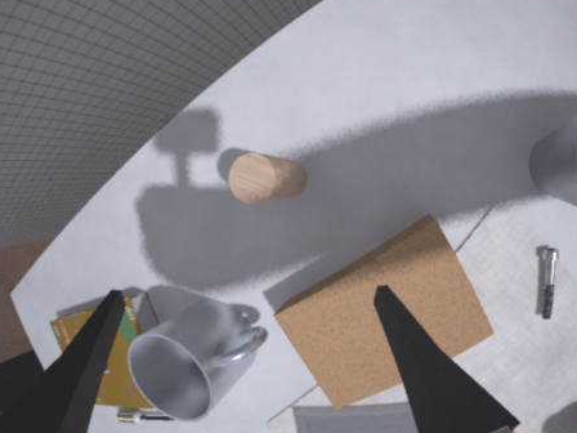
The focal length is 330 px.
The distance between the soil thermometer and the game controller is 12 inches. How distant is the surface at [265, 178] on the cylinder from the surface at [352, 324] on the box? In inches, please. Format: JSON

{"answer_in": 5}

